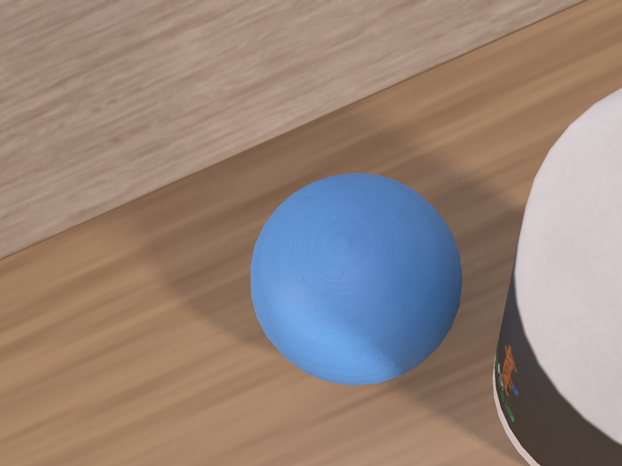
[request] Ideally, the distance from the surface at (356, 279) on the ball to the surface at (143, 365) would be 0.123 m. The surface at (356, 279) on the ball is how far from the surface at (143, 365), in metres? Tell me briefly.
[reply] Approximately 0.092 m.
